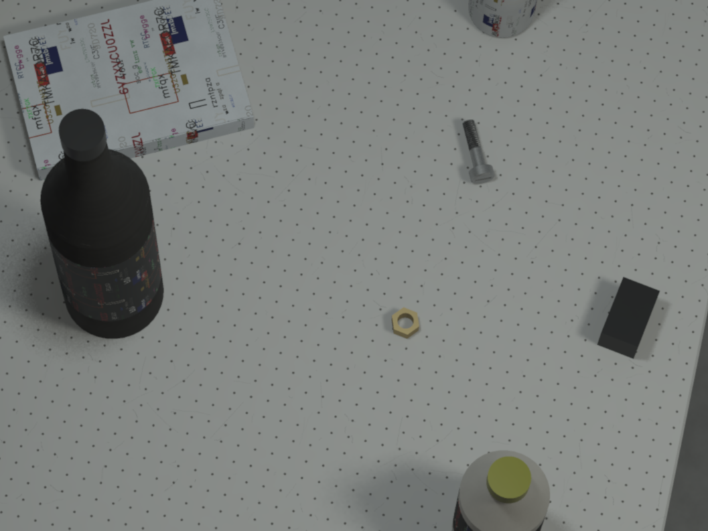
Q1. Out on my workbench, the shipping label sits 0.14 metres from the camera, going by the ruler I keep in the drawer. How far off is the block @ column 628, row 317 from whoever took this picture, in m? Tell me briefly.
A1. About 1.87 metres.

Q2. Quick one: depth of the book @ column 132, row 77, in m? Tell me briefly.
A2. Close to 1.94 metres.

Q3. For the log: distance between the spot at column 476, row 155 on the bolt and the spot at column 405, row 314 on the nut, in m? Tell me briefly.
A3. They're about 0.14 metres apart.

